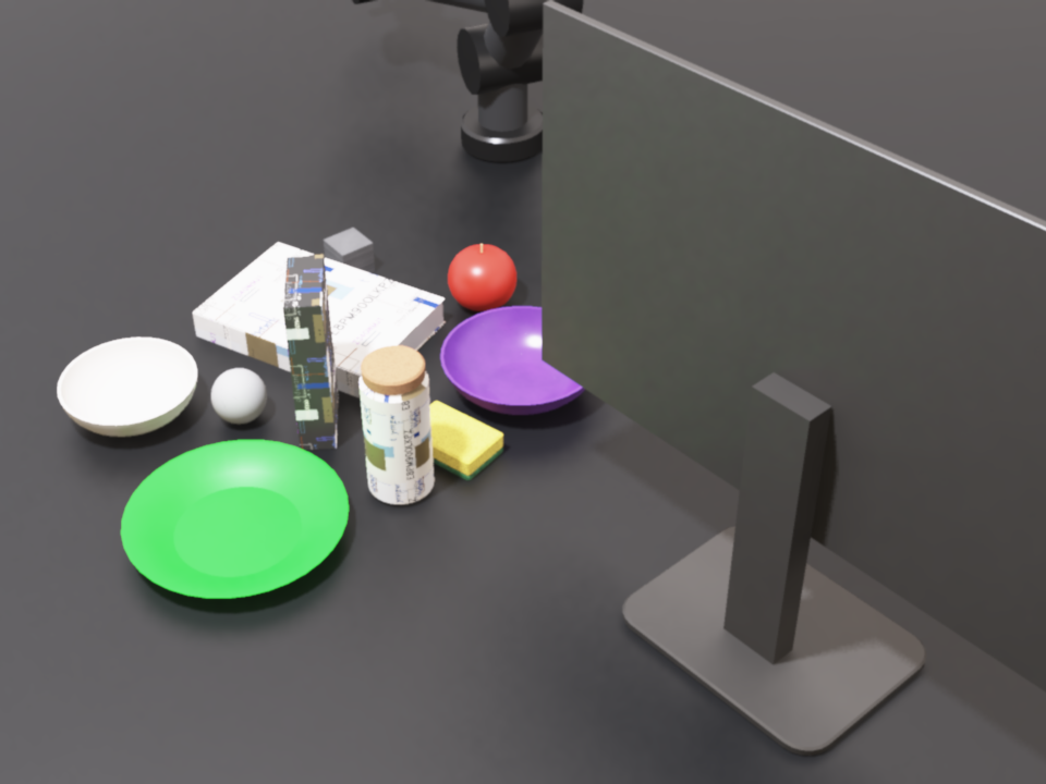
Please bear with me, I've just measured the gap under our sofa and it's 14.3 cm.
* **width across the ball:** 5.5 cm
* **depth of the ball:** 155.4 cm
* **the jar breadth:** 6.3 cm
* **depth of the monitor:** 113.3 cm
